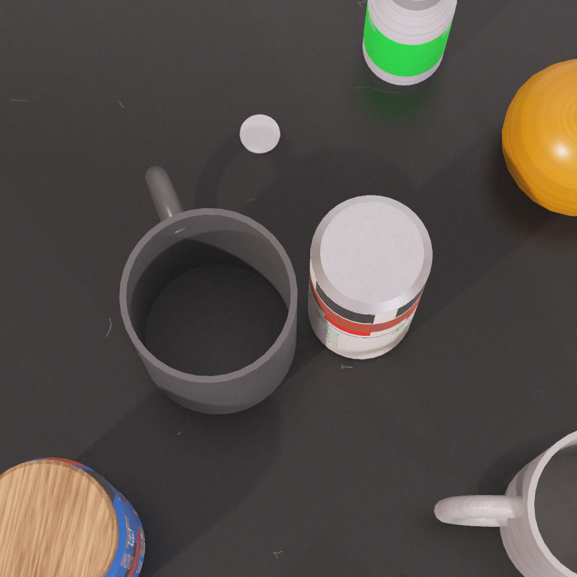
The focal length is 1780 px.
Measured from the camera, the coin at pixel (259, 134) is 91.7 centimetres away.
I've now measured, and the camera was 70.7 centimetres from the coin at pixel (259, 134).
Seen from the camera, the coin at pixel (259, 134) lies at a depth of 70.7 centimetres.
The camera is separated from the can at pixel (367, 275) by 59.2 centimetres.
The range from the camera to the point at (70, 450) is 68.4 centimetres.
